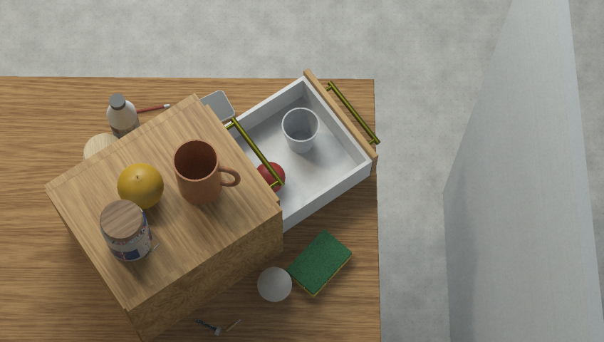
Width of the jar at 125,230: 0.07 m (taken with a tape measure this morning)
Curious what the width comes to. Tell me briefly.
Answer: 0.07 m wide.
